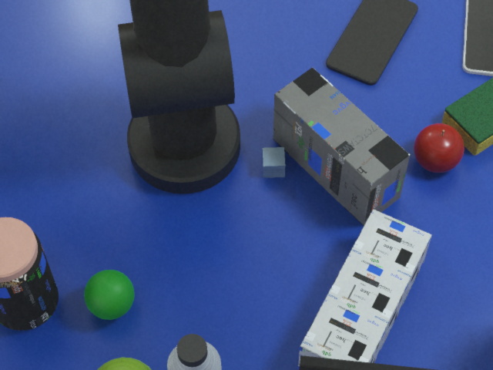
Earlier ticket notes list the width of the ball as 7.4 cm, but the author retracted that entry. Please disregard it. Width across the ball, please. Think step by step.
Distance ≈ 119.3 cm
Edge pixels: (91, 312), (127, 276)
Span in the image = √((127 - 91)² + (312 - 276)²) = 51 px
Focal length ≈ 1060 px
True span = distance × span in the image / focal length = 119.3 × 51 / 1060 = 5.7 cm
